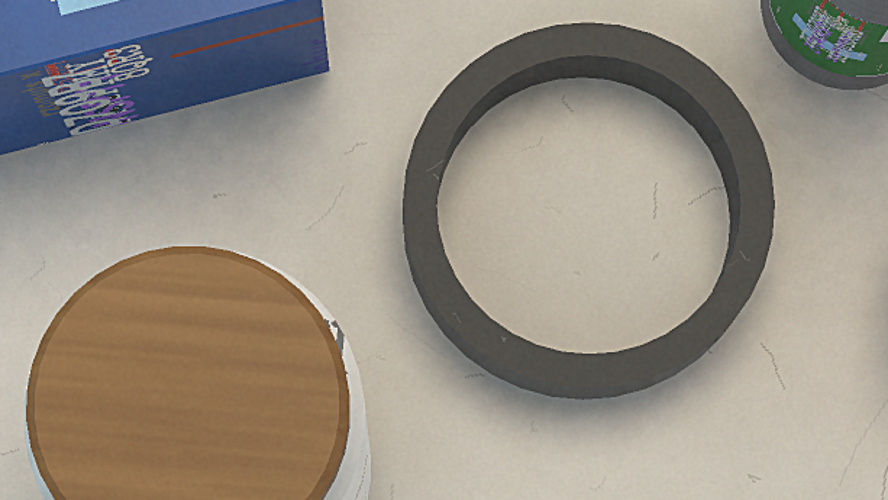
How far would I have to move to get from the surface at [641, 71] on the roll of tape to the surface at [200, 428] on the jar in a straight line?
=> About 19.3 cm.
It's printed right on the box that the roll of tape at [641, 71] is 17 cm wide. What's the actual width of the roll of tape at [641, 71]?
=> 17 cm
